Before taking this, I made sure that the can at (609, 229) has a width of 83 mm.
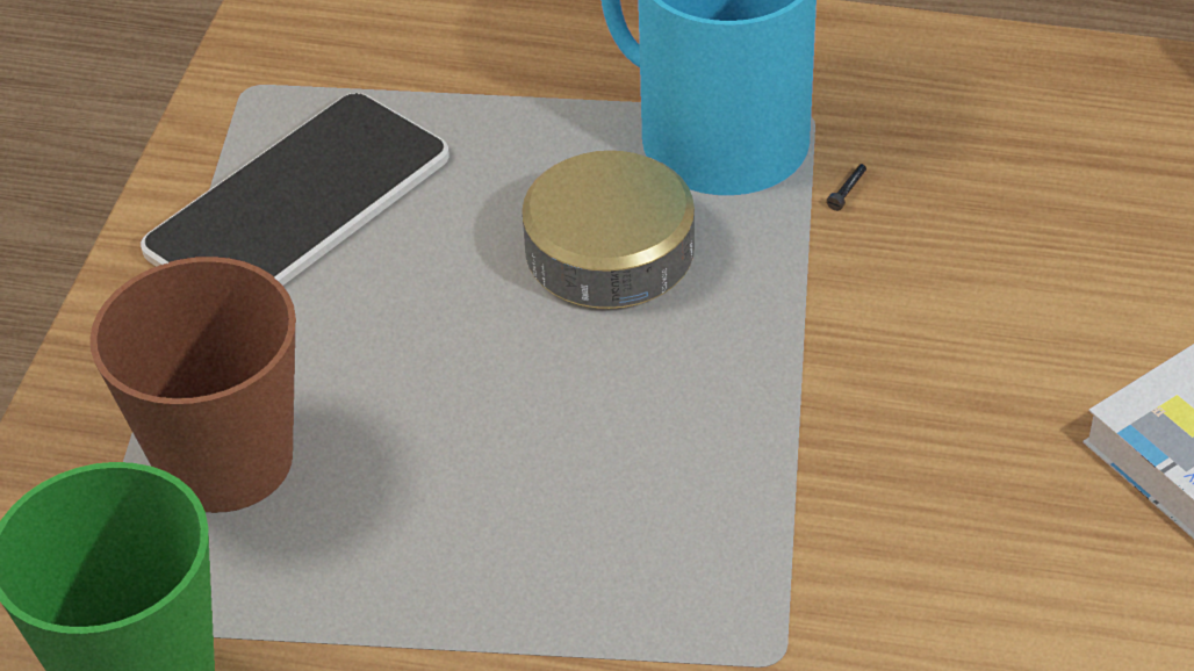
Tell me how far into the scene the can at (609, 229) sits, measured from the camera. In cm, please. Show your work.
Real size = 8.3 cm (given)
Edges: (523, 236), (694, 222)
Size in the image = √((694 - 523)² + (236 - 222)²) = 172 px
Focal length ≈ 2260 px
Depth = focal length × real size / size in the image = 2260 × 8.3 / 172 = 109.1 cm
